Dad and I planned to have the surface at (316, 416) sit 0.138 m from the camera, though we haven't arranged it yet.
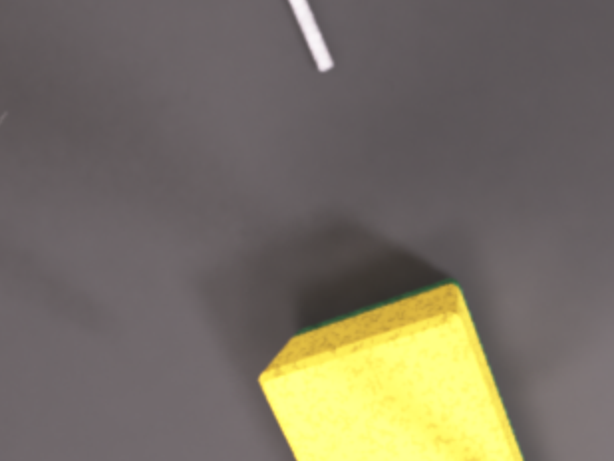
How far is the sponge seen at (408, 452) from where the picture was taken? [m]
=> Estimated at 0.124 m.
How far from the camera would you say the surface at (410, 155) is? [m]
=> Close to 0.149 m.
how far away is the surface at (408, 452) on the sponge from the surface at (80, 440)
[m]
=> Approximately 0.142 m.
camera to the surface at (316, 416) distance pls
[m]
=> Its depth is about 0.13 m.
